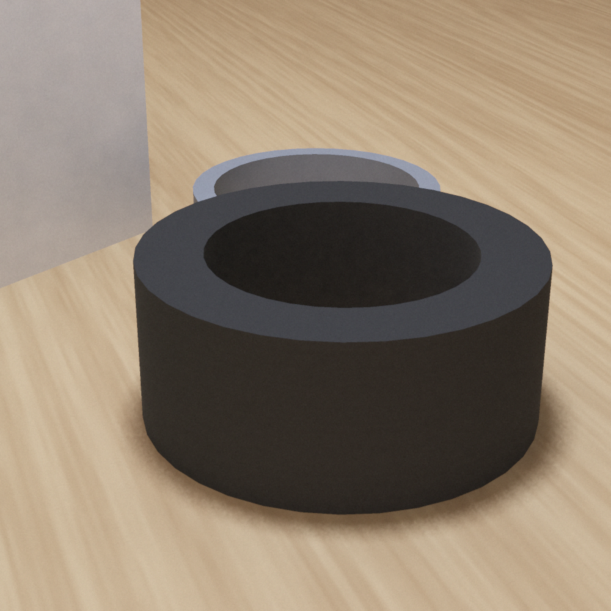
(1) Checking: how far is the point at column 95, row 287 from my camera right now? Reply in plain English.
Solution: In camera coordinates, the point at column 95, row 287 has a depth of 43.6cm.
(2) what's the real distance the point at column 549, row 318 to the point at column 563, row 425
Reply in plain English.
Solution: From the point at column 549, row 318 to the point at column 563, row 425 it is 7cm.
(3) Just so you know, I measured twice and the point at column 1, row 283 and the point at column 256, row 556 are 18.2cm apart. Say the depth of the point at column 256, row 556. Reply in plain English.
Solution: The depth at the point at column 256, row 556 is 29.4cm.
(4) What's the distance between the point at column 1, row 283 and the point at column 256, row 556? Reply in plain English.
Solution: The segment joining the point at column 1, row 283 and the point at column 256, row 556 has a length of 18.2cm.
